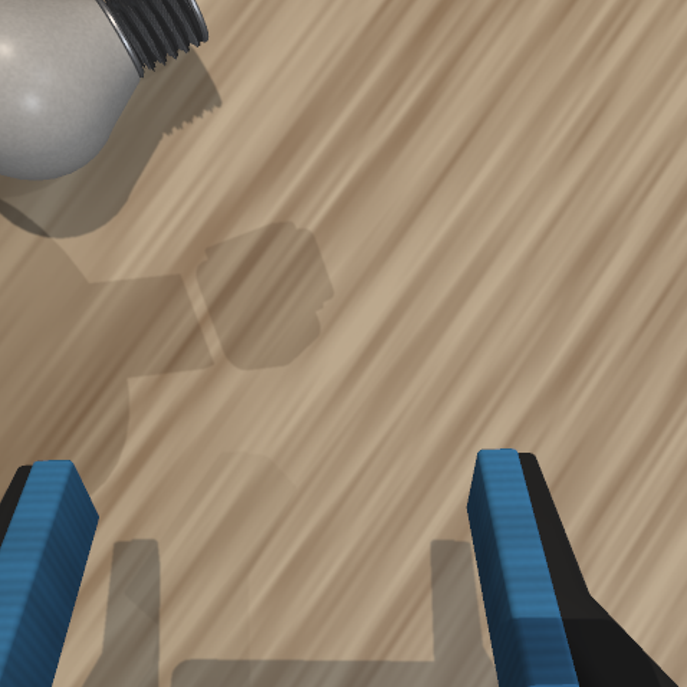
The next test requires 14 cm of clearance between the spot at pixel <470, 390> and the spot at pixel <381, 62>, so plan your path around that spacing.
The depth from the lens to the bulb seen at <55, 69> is 12.2 cm.
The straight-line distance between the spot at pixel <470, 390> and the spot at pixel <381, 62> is 8.2 cm.
